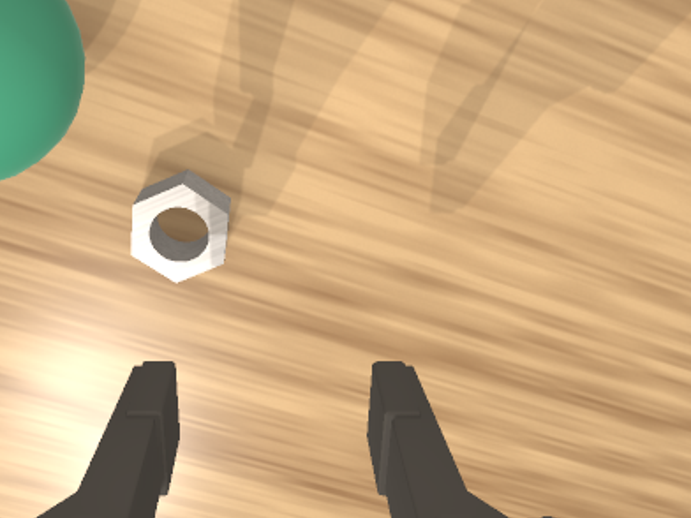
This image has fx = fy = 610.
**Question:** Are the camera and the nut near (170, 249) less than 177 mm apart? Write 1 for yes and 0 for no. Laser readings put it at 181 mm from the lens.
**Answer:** 0

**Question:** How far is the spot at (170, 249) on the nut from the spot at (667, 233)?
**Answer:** Approx. 160 mm

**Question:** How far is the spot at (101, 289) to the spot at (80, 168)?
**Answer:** Approx. 41 mm

